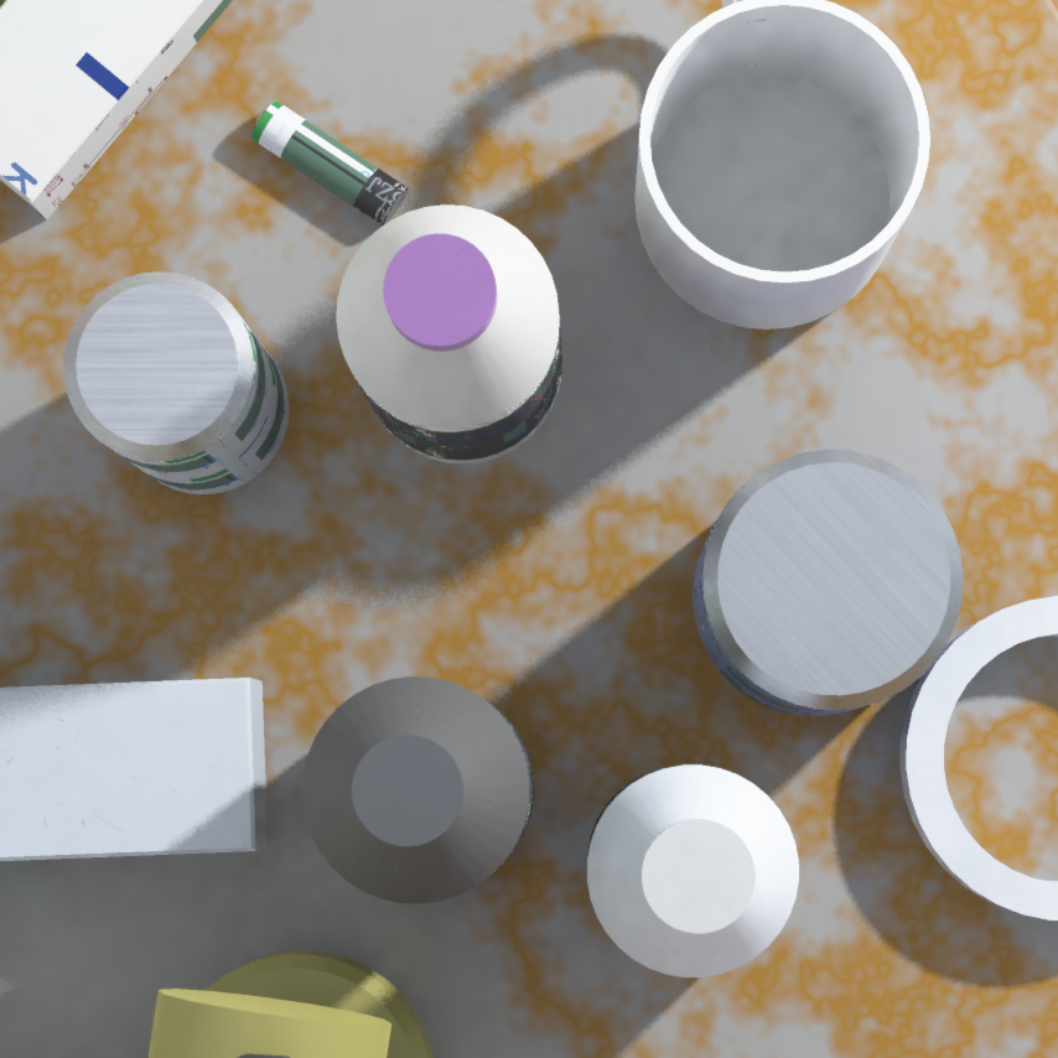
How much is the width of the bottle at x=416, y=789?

The physical width of the bottle at x=416, y=789 comes out to 6 cm.

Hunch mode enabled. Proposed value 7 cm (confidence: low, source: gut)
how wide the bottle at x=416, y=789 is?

The width of the bottle at x=416, y=789 is 6 cm.

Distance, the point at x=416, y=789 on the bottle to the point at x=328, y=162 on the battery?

Between the point at x=416, y=789 on the bottle and the point at x=328, y=162 on the battery, the distance is 24 cm.

